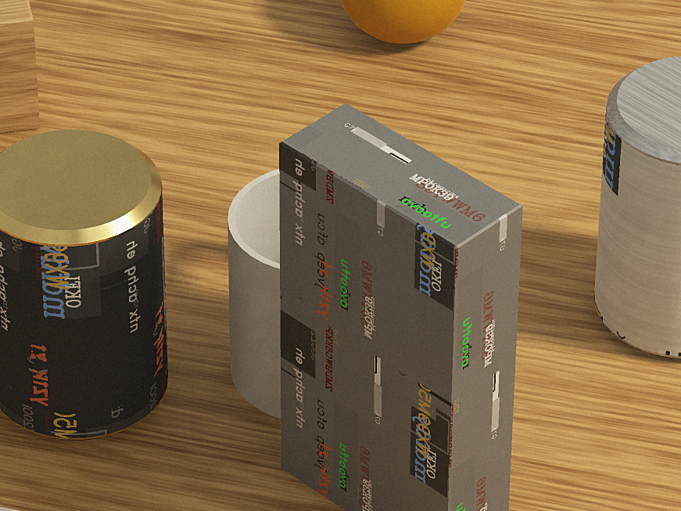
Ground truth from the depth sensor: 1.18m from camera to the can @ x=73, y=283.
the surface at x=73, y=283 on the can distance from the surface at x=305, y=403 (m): 0.08
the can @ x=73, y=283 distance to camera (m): 1.18
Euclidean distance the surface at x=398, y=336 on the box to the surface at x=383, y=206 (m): 0.05
